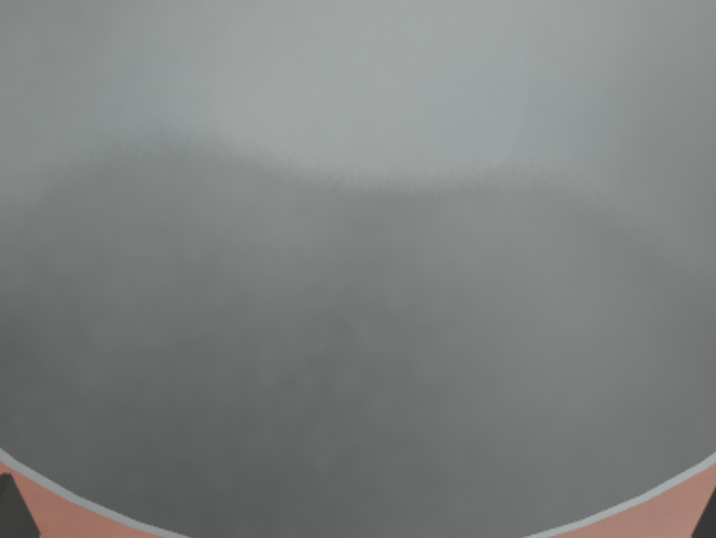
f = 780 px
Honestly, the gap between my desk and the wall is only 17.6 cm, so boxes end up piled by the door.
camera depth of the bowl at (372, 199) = 21.3 cm
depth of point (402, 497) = 20.9 cm
